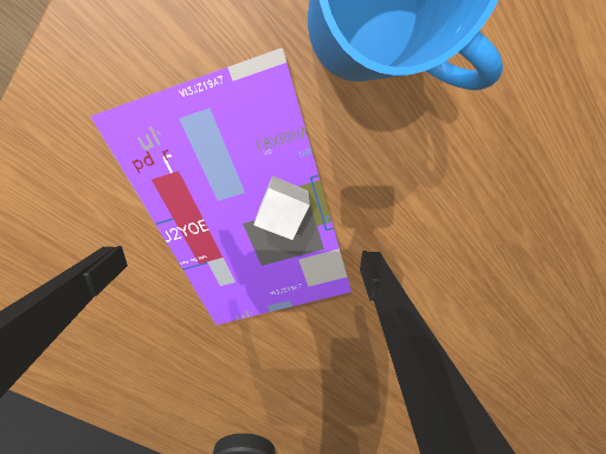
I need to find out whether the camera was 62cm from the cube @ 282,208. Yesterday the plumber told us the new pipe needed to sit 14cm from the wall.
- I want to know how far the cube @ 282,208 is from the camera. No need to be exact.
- 19cm.
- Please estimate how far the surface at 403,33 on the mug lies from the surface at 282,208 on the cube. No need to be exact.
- 14cm.
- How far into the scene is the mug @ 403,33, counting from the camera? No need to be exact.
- 18cm.
